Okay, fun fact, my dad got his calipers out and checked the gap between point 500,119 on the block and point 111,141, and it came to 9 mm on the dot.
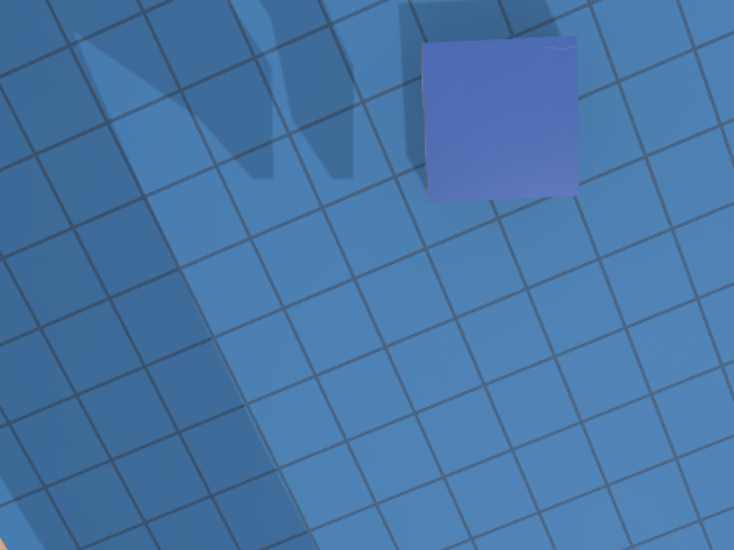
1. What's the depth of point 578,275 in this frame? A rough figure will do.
22 cm
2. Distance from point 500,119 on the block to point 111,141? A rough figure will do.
9 mm can't be right. It looks like about 9 cm.
